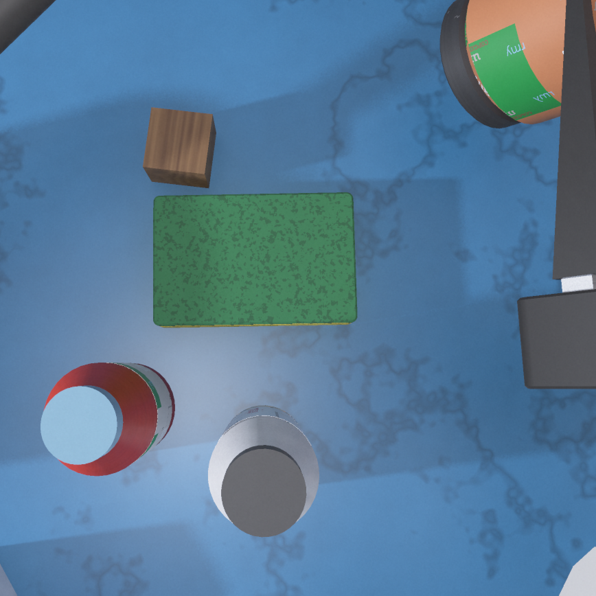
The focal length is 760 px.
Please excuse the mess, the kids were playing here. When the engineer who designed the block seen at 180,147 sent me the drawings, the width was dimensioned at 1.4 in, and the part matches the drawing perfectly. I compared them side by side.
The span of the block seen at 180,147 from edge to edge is 1.4 in.
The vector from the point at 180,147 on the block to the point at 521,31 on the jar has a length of 6.9 in.
